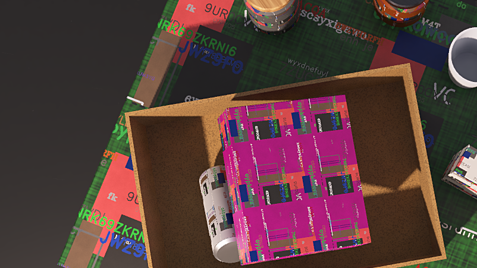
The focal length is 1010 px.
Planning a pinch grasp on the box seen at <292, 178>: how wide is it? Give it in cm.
17
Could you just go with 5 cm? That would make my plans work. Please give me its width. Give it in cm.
17
